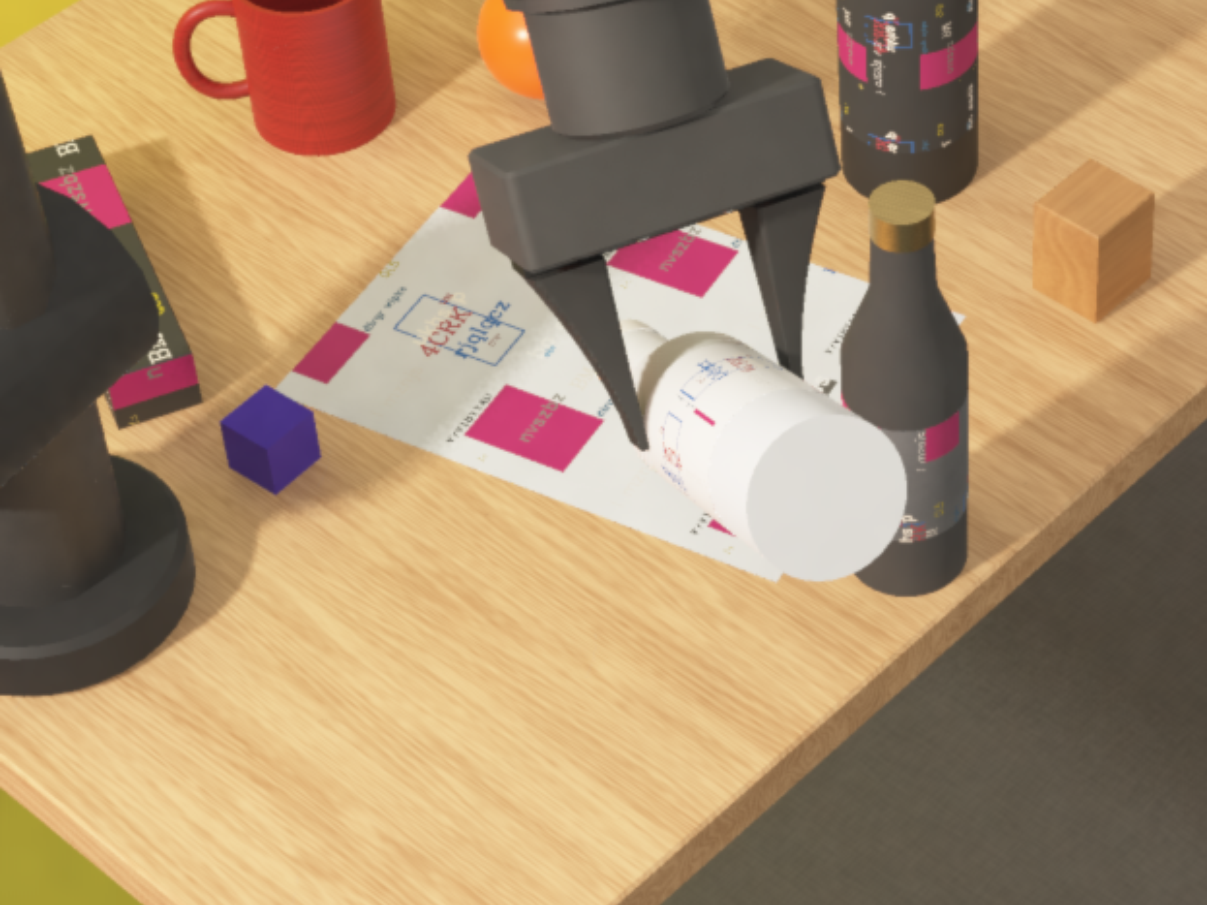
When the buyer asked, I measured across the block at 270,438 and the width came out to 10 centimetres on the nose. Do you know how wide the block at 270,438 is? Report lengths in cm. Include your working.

Actual size = 10.0 cm (your figure)
No estimate is needed, so the answer is 10.0 cm.
